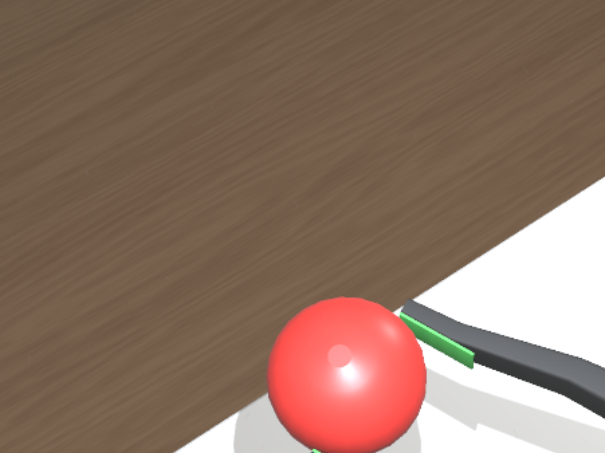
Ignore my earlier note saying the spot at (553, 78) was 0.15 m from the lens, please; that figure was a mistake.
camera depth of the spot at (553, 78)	2.02 m
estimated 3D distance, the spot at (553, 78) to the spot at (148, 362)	0.82 m
